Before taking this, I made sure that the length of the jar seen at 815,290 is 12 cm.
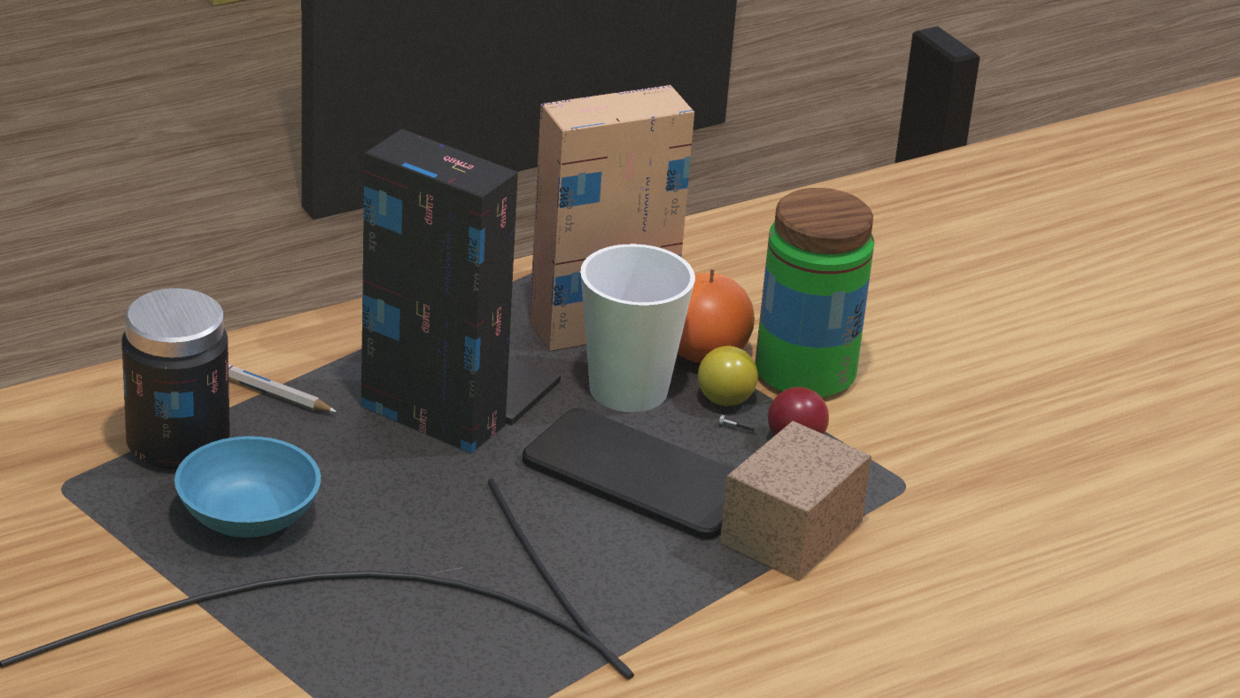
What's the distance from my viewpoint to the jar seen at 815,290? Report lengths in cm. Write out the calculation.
Real span = 12.0 cm (from the question)
Edges: (802, 386), (828, 189)
Span in the image = sqrt((828 - 802)**2 + (386 - 189)**2) = 199 px
Focal length ~ 2720 px
Distance from the camera = focal length * real span / span in the image = 2720 * 12.0 / 199 = 164.0 cm
